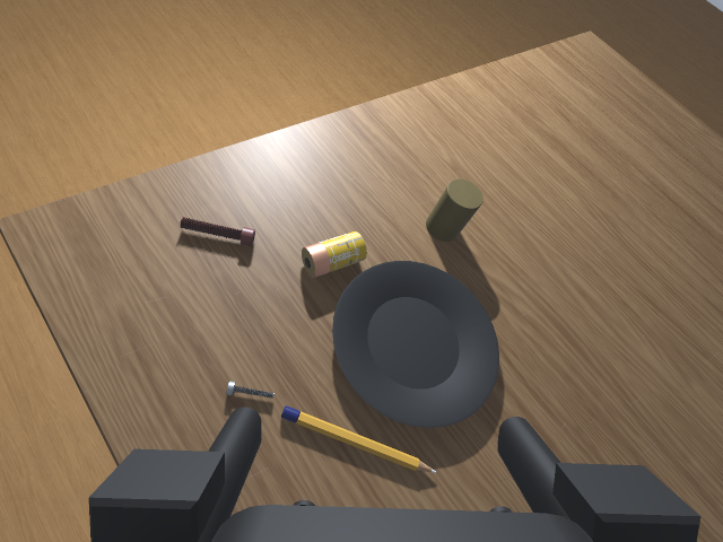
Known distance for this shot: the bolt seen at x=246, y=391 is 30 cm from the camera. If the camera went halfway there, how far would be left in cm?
15 centimeters
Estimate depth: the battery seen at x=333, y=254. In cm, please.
35.2 centimeters
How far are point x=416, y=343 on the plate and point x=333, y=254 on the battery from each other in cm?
10.1 centimeters
